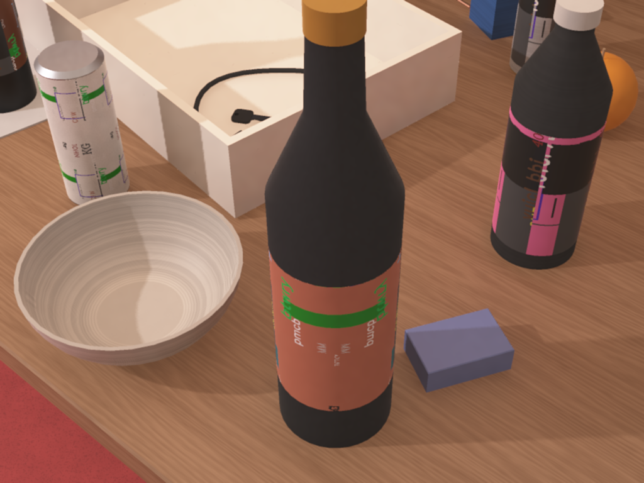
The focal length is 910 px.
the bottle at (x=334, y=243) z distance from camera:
18.5 in
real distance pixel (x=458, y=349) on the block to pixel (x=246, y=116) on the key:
13.3 in
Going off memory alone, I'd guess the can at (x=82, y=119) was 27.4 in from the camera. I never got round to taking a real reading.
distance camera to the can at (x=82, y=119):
27.8 in
